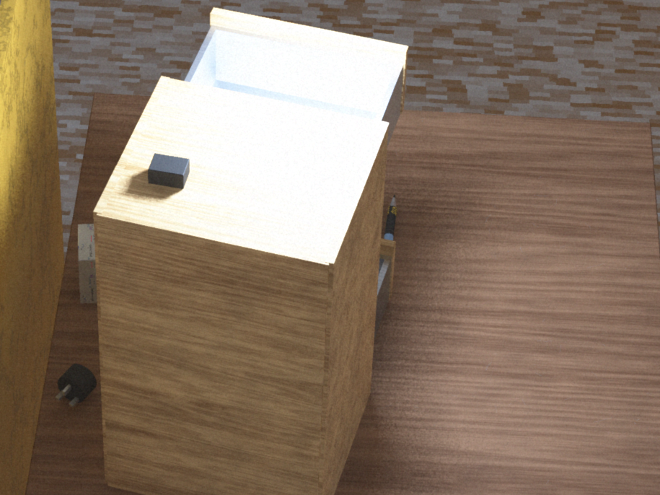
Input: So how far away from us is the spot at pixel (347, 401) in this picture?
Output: 3.15 m
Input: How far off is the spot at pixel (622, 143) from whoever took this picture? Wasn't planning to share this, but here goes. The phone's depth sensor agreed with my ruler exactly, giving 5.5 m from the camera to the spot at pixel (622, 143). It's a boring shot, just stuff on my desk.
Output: 5.5 m
